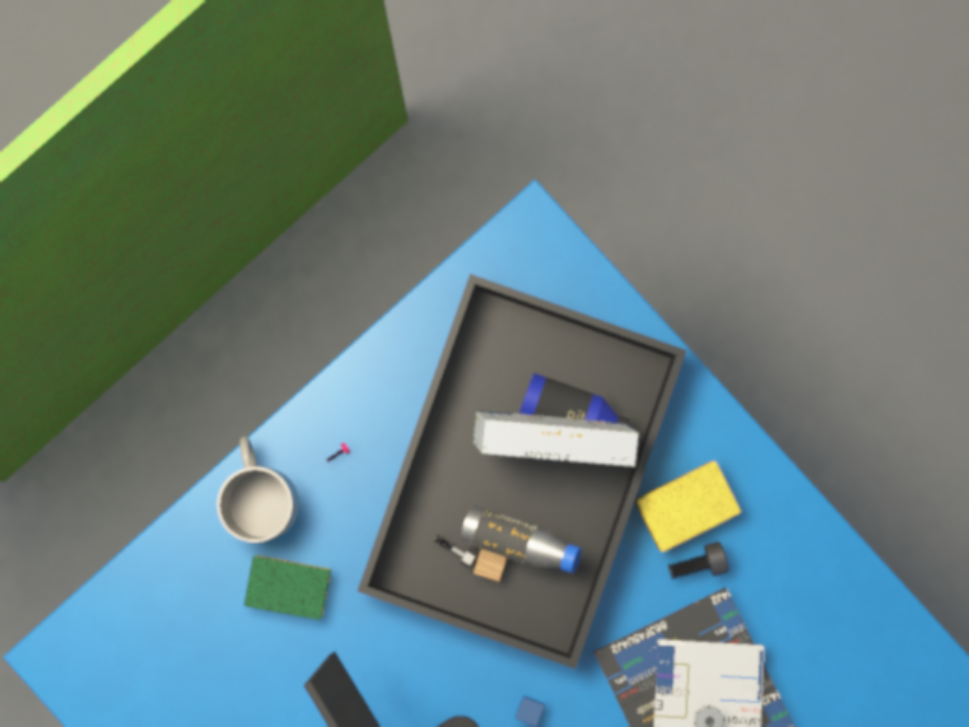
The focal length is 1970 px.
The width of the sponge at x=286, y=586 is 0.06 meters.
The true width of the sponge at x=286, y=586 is 0.06 meters.
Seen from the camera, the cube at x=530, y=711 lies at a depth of 2.38 meters.
